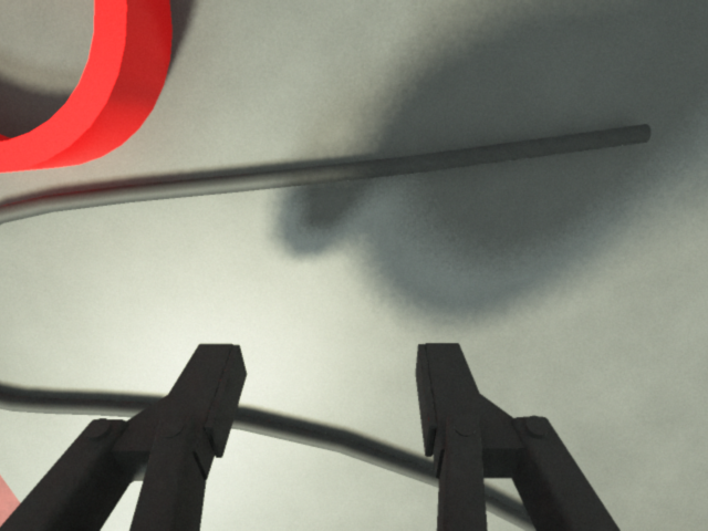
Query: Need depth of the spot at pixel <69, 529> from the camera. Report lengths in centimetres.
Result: About 7.9 cm.
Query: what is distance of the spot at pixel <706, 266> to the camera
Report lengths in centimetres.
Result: About 14 cm.
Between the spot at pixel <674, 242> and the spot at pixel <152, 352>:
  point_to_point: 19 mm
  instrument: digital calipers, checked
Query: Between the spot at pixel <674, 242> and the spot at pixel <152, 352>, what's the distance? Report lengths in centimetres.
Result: About 18.9 cm, going by the photo. Is 19 mm a typo?
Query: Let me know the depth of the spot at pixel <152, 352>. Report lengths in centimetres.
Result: About 16 cm.
